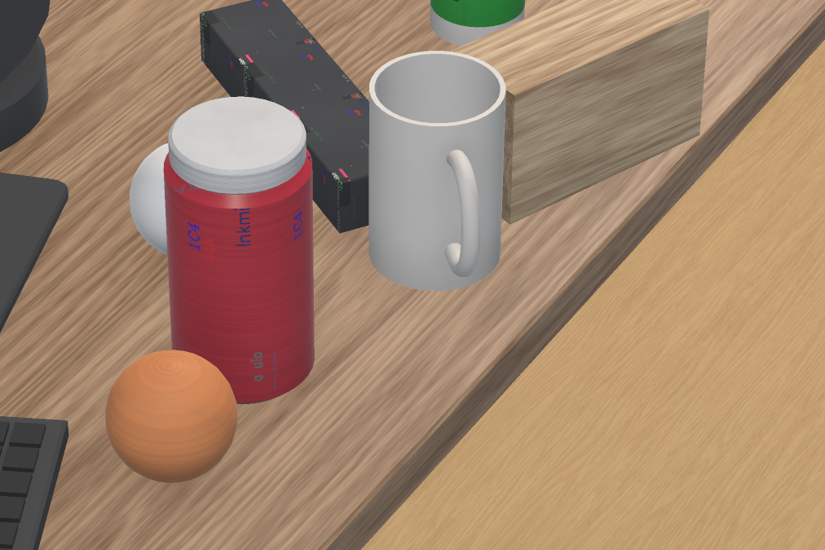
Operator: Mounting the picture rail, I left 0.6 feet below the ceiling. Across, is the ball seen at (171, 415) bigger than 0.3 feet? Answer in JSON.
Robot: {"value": false}
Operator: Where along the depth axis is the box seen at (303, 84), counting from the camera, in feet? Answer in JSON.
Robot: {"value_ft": 5.9}
